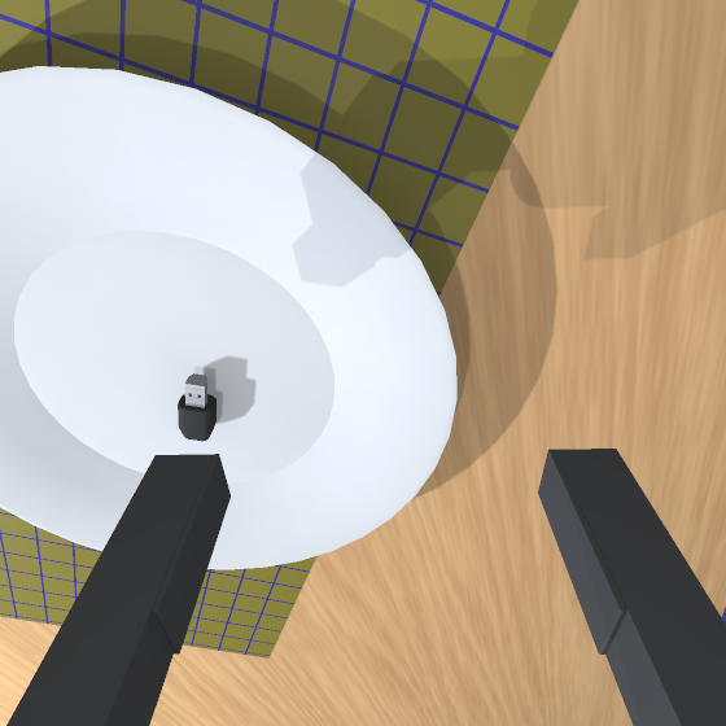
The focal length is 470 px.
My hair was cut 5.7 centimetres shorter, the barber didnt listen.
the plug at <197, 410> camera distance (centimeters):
20
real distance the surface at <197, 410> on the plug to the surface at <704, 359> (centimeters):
21
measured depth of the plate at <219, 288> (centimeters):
18
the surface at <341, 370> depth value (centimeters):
20
